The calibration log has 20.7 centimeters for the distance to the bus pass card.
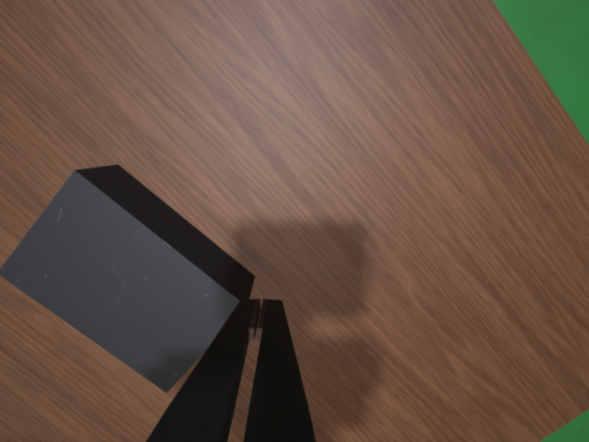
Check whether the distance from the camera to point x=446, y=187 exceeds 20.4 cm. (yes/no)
no
